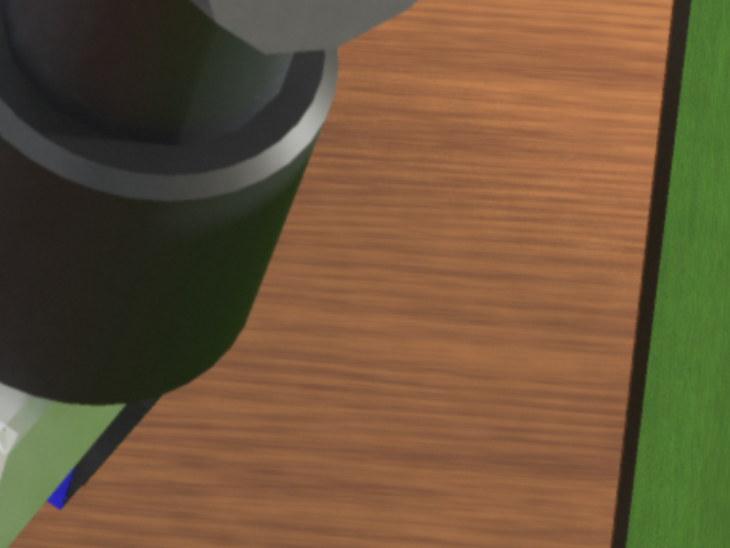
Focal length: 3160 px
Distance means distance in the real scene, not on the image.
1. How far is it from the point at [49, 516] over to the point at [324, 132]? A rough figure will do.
38 cm
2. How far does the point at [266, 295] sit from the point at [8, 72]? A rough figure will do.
158 cm
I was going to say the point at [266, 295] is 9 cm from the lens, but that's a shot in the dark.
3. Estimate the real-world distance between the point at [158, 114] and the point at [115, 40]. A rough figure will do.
2 cm
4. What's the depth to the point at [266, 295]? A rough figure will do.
211 cm
